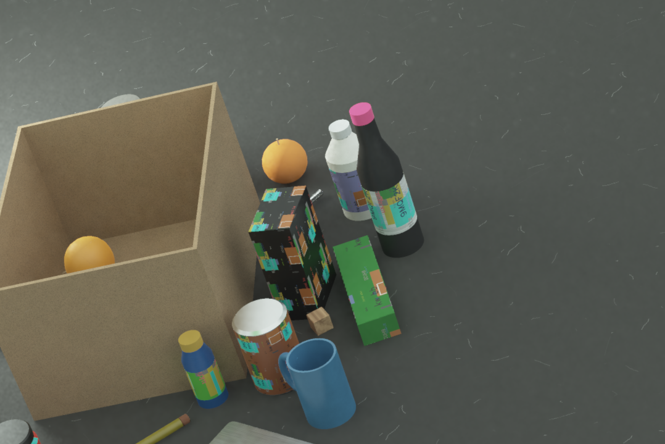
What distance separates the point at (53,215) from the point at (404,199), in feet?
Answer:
1.8 ft
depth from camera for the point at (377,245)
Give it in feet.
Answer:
10.5 ft
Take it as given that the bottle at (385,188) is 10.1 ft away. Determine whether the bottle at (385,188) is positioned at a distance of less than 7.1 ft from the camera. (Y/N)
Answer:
N
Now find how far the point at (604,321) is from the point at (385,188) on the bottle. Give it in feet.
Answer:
1.2 ft
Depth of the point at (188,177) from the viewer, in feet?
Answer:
10.9 ft
